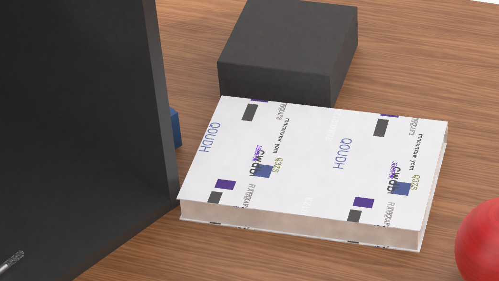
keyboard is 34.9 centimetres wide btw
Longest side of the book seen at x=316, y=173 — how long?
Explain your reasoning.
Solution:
Depth ≈ 115.7 cm
Opposite edges: (195, 154), (435, 187)
Apparent span = sqrt((435 - 195)^2 + (187 - 154)^2) = 242 px
Focal length ≈ 1410 px
True span = depth * apparent span / focal length = 115.7 * 242 / 1410 = 19.9 cm
